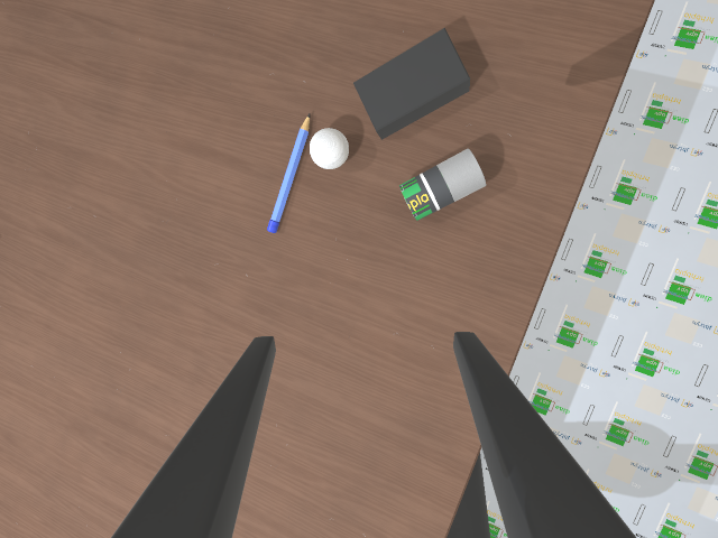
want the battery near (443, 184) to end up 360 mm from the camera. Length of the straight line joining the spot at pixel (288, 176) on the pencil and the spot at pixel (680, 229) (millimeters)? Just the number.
855

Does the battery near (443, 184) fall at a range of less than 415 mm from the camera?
yes

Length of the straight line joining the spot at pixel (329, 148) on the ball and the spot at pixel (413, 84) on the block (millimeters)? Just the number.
83

